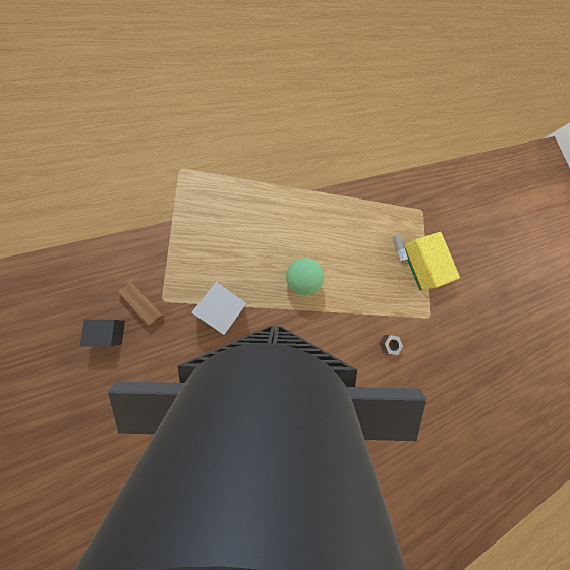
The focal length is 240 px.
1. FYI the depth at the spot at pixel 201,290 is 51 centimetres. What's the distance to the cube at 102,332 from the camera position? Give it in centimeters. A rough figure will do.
42
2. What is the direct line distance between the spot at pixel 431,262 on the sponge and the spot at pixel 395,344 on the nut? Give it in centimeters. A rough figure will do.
22
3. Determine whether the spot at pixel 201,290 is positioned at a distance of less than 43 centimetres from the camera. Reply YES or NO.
NO.
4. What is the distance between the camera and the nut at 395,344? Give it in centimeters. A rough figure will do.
58
